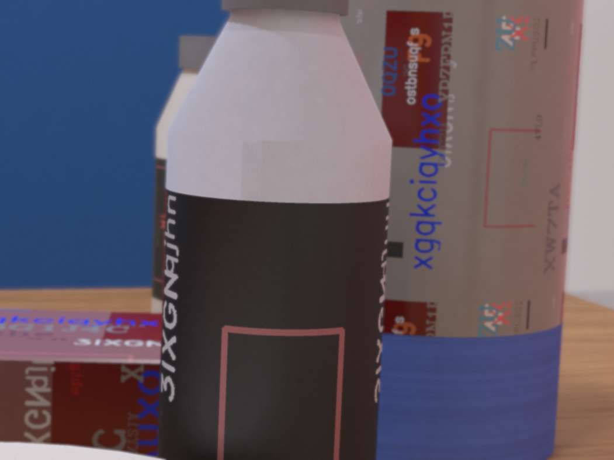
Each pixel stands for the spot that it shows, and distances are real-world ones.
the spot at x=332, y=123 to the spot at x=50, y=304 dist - 0.339 m.
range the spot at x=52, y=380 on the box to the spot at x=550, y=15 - 0.171 m.
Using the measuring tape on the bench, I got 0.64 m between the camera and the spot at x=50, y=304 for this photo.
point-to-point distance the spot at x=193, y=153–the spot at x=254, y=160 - 0.017 m.
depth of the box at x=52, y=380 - 0.385 m.
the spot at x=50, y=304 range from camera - 0.64 m.
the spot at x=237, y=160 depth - 0.305 m.
